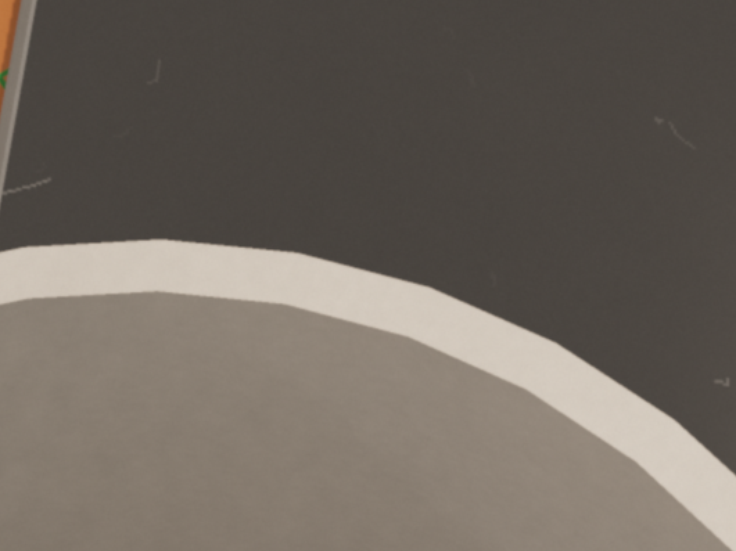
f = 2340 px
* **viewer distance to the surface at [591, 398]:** 0.118 meters.
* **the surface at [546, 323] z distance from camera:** 0.225 meters.
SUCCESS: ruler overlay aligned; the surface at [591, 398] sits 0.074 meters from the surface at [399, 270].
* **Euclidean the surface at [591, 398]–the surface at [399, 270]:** 0.074 meters.
